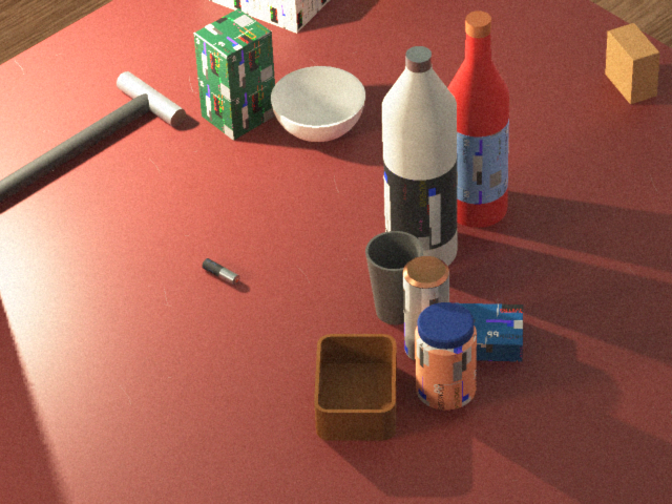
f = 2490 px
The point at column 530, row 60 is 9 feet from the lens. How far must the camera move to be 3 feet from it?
6 feet
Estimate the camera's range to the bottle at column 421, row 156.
8 feet
